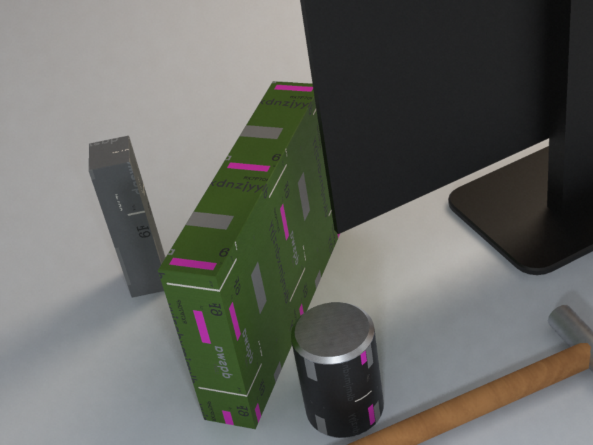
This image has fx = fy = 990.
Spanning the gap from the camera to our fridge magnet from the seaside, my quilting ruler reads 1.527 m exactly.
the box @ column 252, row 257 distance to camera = 0.877 m
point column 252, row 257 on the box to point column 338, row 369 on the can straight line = 0.125 m
